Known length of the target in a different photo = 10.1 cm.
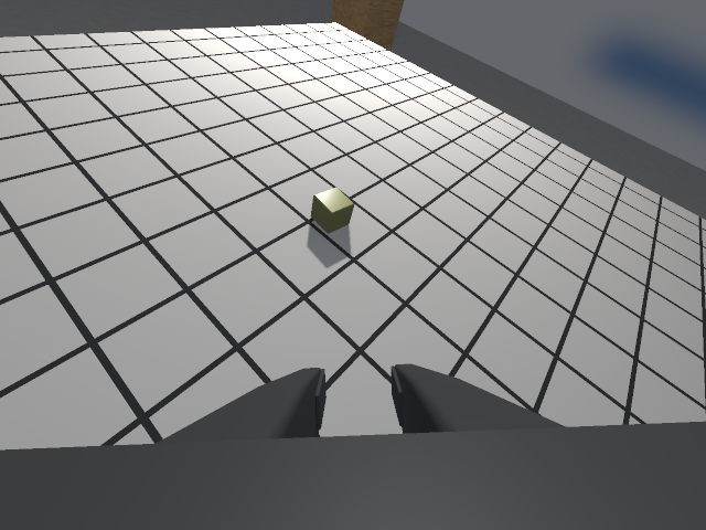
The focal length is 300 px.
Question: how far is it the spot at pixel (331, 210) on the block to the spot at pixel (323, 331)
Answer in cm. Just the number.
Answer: 8.3

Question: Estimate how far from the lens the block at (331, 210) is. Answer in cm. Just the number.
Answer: 20.4

